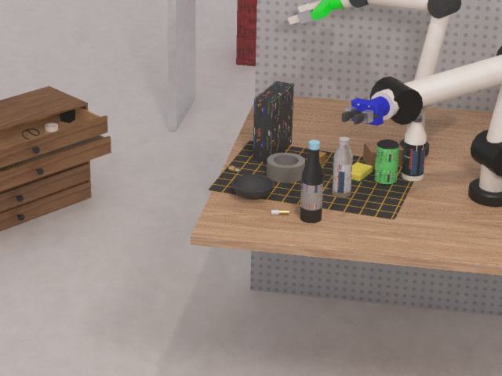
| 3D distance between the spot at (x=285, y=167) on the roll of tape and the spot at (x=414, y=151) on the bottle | 1.3 feet |
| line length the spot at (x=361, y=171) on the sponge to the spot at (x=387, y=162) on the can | 0.3 feet |
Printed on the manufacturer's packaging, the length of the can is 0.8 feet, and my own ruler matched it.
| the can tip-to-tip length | 0.8 feet |
